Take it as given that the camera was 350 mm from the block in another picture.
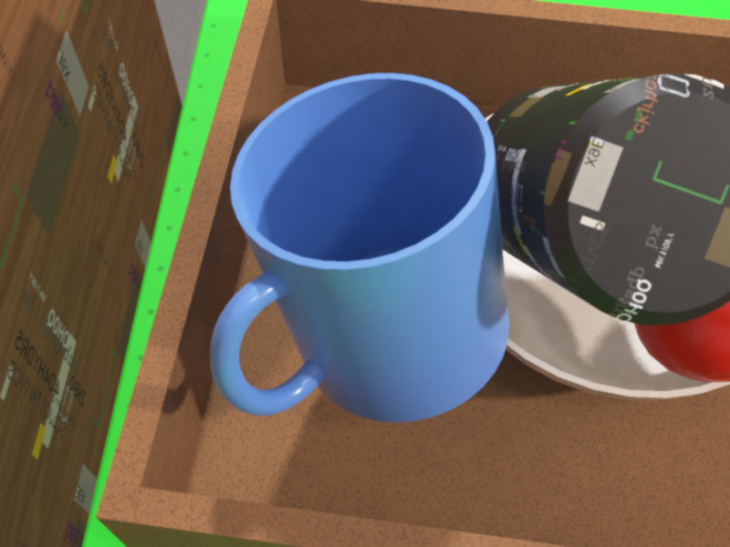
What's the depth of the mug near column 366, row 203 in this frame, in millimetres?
368 mm

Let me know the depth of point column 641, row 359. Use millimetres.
418 mm

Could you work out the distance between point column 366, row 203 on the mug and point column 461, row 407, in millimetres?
116 mm

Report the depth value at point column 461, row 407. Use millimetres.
413 mm

